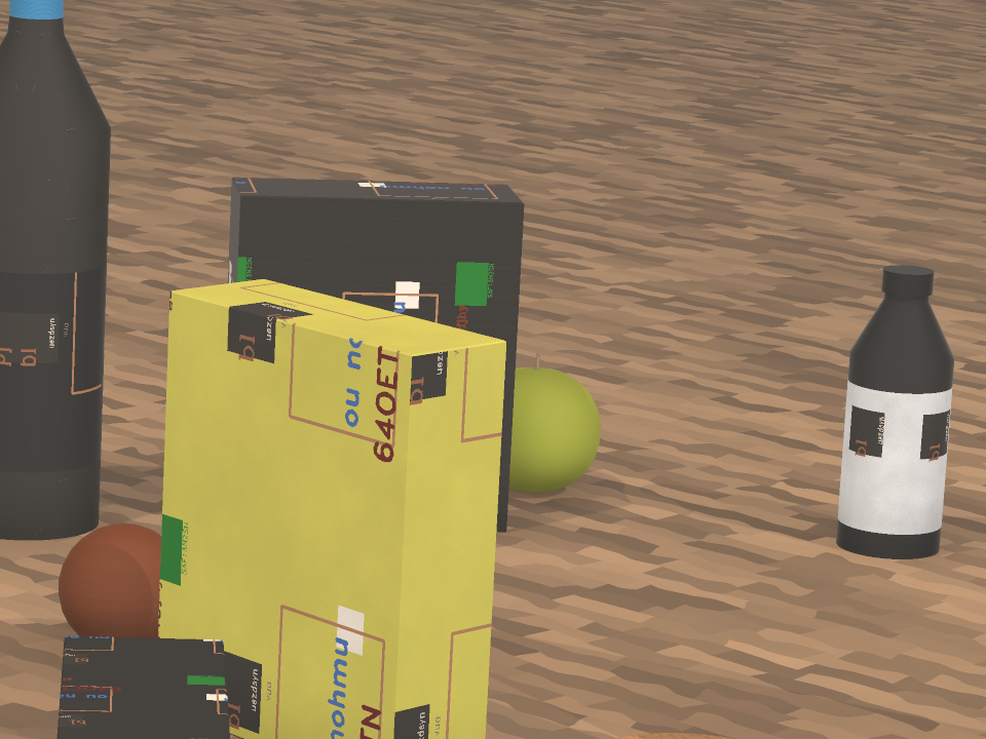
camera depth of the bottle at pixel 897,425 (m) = 2.22
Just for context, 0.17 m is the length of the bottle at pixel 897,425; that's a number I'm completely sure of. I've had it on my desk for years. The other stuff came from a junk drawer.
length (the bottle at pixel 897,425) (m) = 0.17
